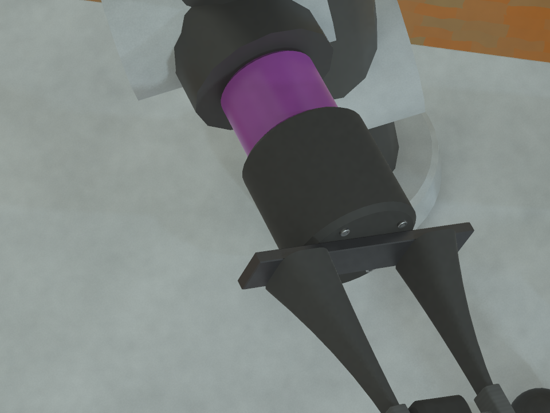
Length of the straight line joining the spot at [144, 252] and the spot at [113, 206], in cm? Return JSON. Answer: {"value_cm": 4.7}
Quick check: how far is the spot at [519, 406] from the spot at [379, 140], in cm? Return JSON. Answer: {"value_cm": 19.7}
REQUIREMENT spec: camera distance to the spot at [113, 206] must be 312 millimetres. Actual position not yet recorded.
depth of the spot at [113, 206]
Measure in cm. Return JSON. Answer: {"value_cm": 124.6}
